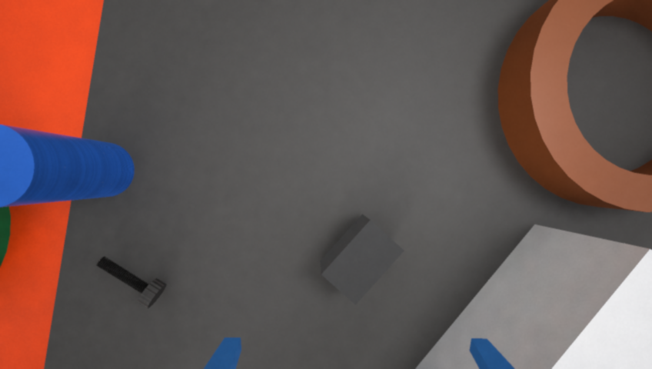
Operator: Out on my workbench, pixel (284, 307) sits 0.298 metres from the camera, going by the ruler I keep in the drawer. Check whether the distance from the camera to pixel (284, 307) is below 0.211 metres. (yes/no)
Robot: No.
